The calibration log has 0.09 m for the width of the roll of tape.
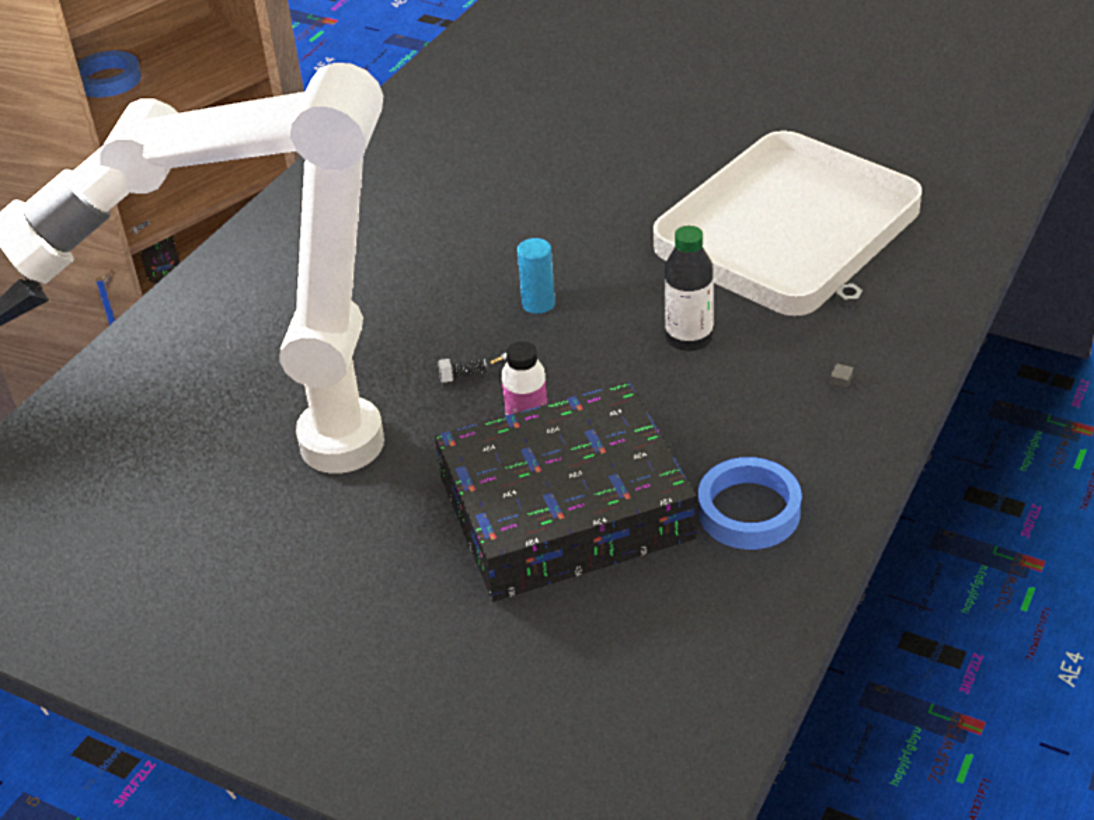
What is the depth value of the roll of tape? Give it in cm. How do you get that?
Physical size ≈ 9.0 cm (given)
Edge pixels: (699, 503), (800, 503)
Apparent size = 800 − 699 = 101 px
Focal length ≈ 1590 px
Depth = focal length × physical size / apparent size = 1590 × 9.0 / 101 = 141.7 cm
